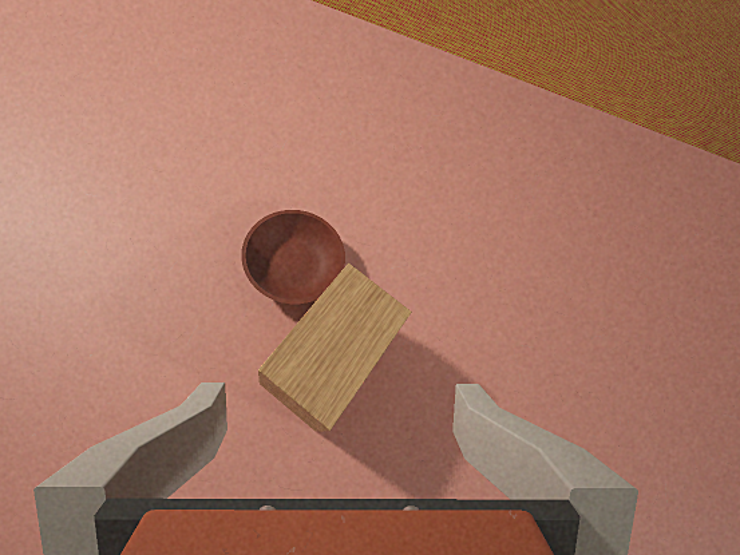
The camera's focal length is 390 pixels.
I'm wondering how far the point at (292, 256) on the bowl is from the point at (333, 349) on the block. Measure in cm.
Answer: 10.9 cm
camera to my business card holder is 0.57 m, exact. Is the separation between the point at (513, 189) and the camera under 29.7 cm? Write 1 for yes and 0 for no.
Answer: 0
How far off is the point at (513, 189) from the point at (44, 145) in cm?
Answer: 41.5 cm
